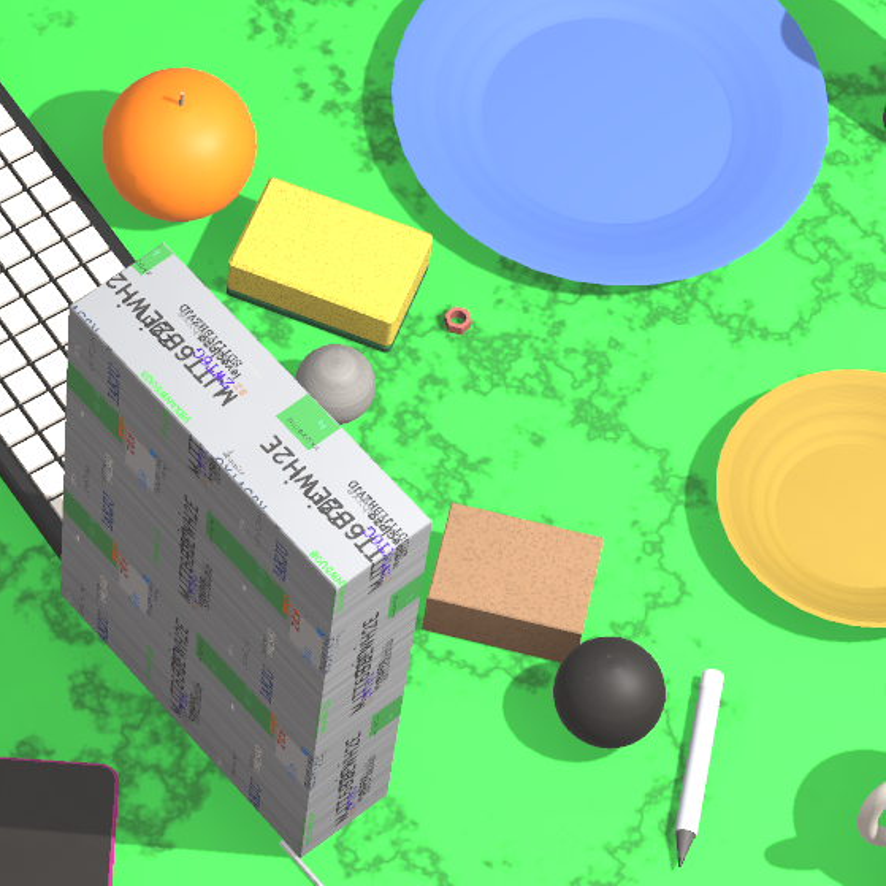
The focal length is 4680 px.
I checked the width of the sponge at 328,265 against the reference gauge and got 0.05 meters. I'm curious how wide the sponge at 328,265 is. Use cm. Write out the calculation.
True size: about 5.0 cm, as given
So the width is 5.0 cm.
